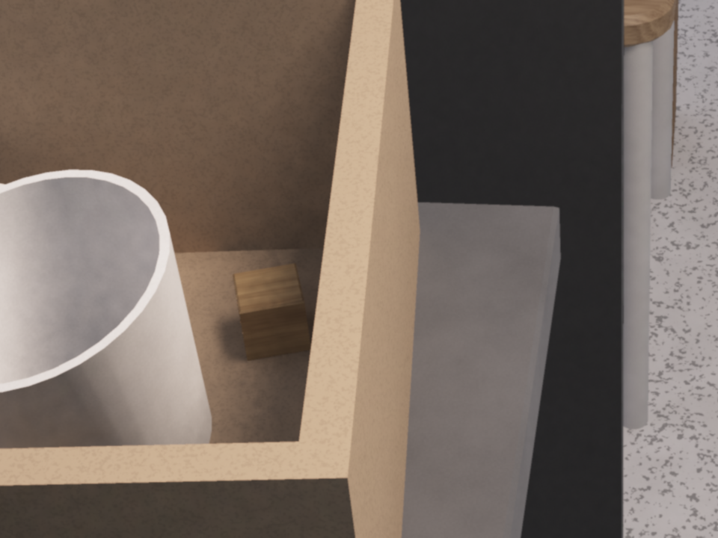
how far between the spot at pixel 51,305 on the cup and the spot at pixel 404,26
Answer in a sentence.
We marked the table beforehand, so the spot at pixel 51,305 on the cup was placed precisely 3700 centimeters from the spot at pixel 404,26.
3700 centimeters can't be right. It looks like about 44 centimeters.

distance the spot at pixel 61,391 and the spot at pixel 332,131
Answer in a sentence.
That's roughly 20.8 centimeters.

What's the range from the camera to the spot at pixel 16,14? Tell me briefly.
65 centimeters.

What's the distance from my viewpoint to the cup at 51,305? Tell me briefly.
About 57.7 centimeters.

